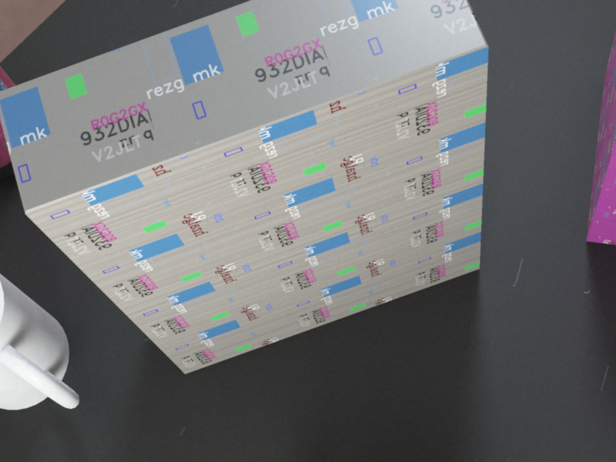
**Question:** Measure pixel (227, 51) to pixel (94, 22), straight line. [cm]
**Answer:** 36.7

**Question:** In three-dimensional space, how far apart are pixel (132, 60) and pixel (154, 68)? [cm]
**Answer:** 1

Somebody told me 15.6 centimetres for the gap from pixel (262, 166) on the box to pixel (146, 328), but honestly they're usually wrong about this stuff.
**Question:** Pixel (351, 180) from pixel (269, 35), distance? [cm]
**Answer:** 9

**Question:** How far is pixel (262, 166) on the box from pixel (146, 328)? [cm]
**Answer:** 16.7

